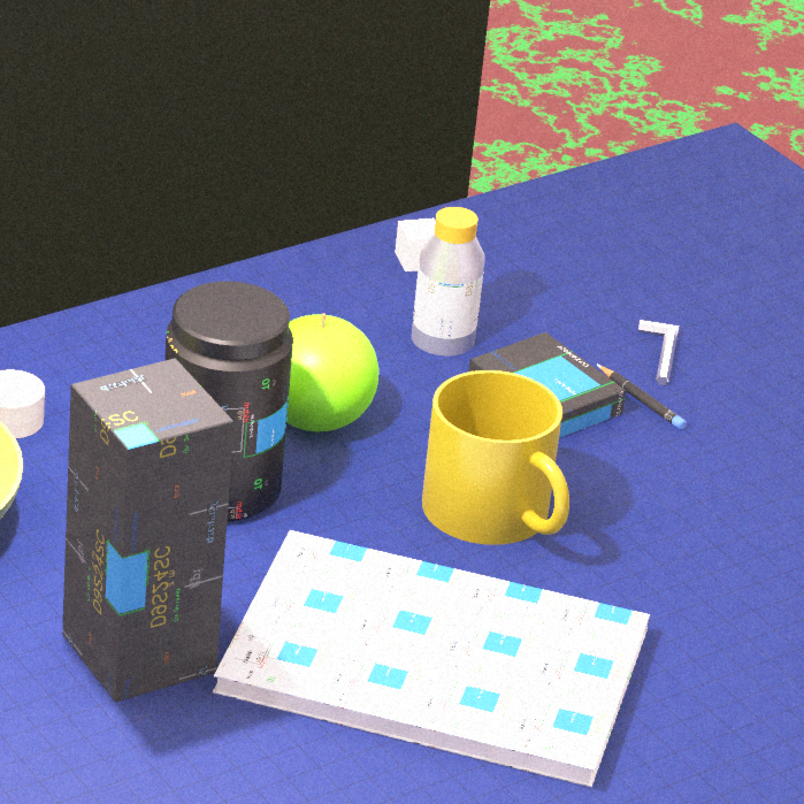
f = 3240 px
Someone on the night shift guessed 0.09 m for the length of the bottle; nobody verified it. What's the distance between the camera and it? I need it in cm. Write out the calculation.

Real span ~ 11.1 cm
Opposite edges: (441, 355), (457, 207)
Span in pixels = sqrt((457 - 441)**2 + (355 - 207)**2) = 149 px
Distance = focal length * real span / span in pixels = 3240 * 11.1 / 149 = 241.4 cm
